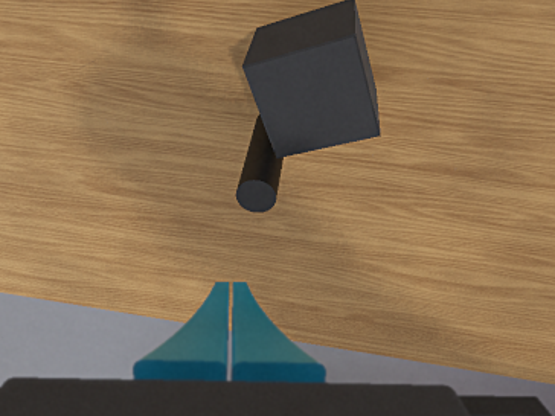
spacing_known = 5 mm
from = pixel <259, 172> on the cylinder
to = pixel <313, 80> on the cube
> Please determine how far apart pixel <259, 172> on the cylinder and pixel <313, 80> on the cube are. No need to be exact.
I think there's been a mix-up: it looks like 5 centimeters, not 5 mm.
